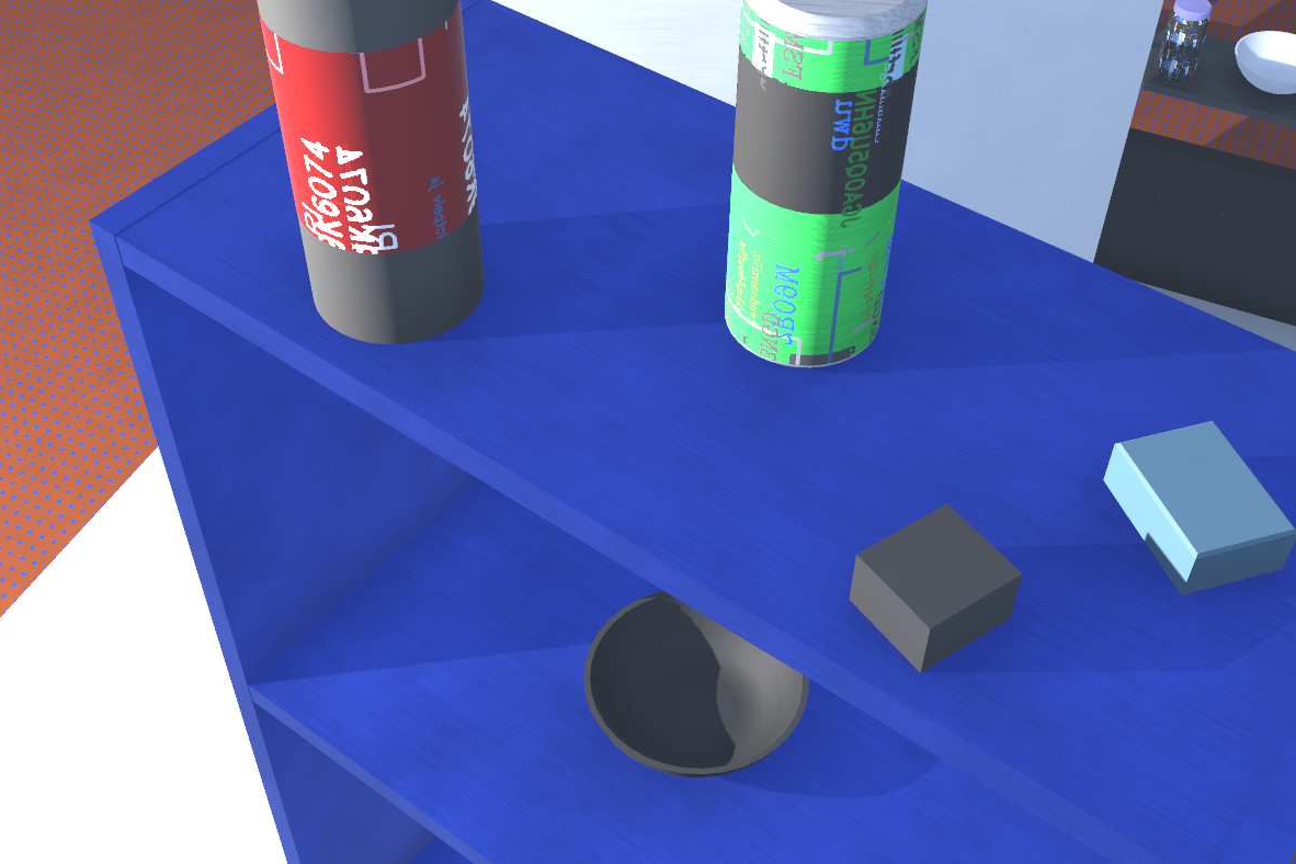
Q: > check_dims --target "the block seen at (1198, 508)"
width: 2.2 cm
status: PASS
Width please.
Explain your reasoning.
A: Actual span ≈ 2.2 cm (your figure)
No estimate is needed, so the answer is 2.2 cm.
